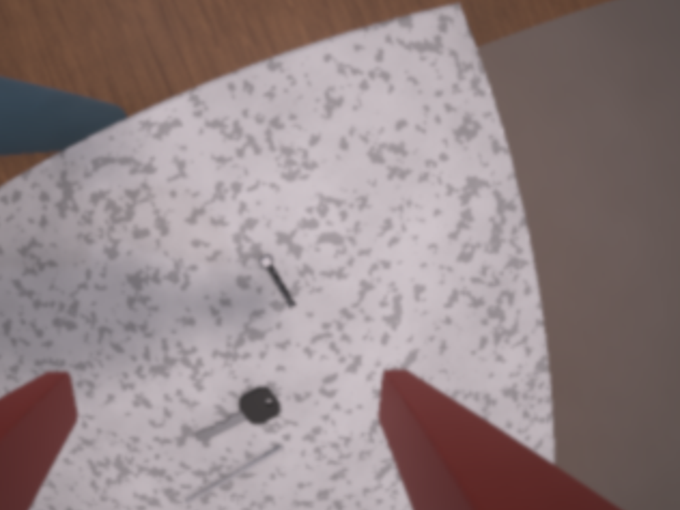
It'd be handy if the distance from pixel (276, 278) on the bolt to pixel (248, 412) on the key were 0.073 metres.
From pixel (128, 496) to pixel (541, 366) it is 0.261 metres.
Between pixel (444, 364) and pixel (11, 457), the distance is 0.216 metres.
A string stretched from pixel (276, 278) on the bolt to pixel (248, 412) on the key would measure 0.074 metres.
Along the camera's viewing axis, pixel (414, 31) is 0.207 metres out.
